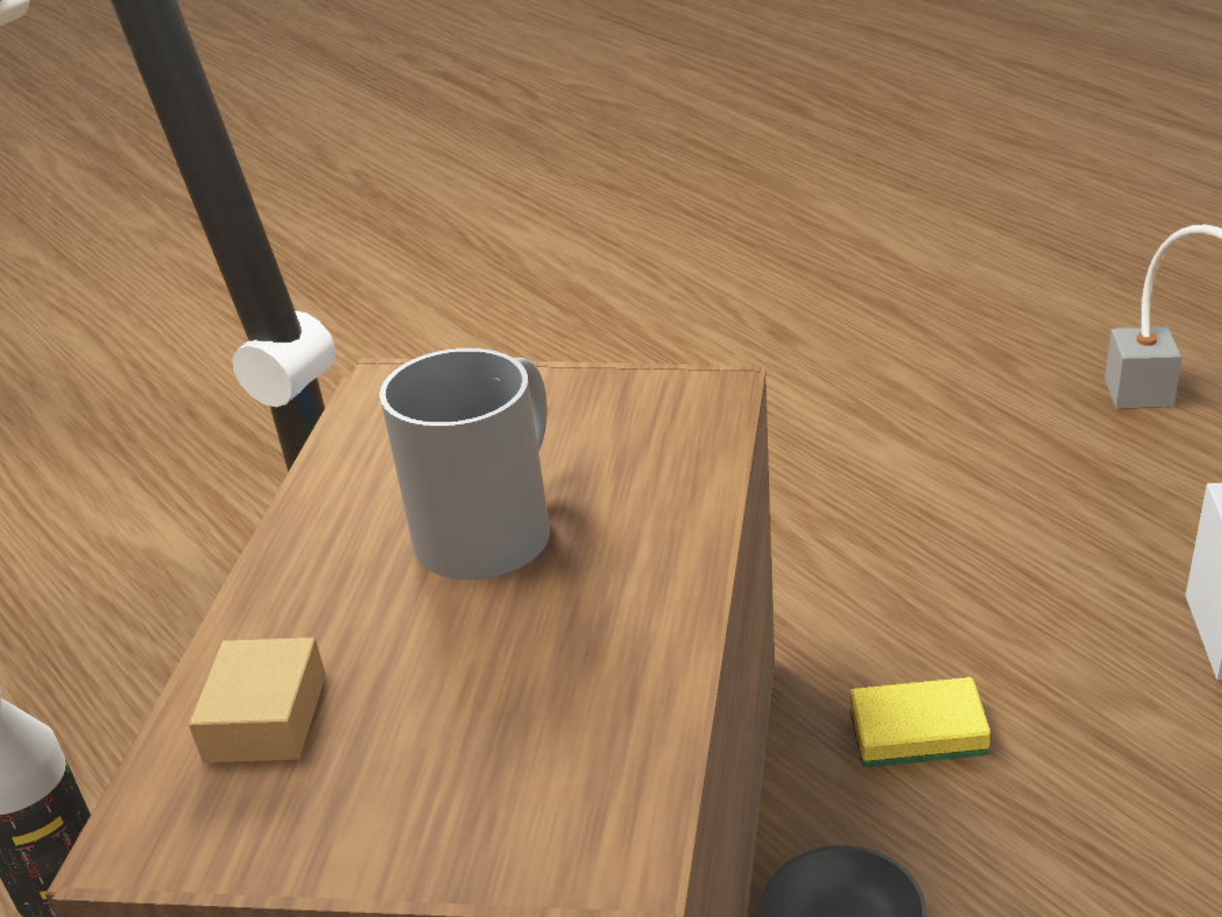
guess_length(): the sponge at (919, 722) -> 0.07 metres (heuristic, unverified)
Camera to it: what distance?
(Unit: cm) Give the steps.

Actual size ≈ 9.7 cm
Opposite edges: (854, 728), (984, 715)
Size in the image = sqrt((984 - 854)^2 + (728 - 715)^2) = 131 px
Focal length ≈ 1480 px
Distance from the camera = focal length * actual size / size in the image = 1480 * 9.7 / 131 = 109.6 cm
